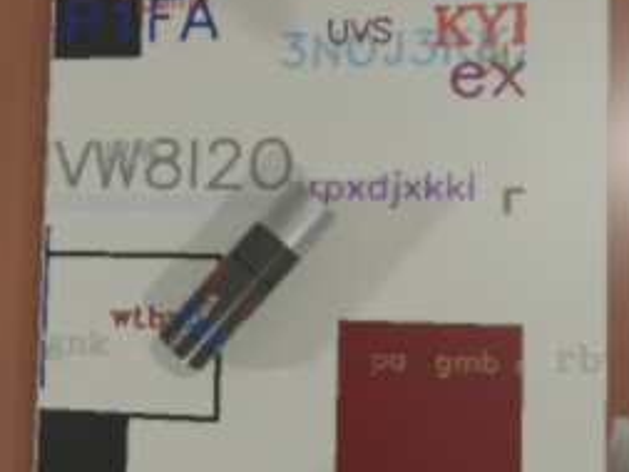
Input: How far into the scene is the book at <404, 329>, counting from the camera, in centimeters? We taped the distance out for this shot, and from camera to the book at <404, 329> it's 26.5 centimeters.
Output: 26.5 centimeters
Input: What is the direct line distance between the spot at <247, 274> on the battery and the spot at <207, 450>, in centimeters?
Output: 6 centimeters
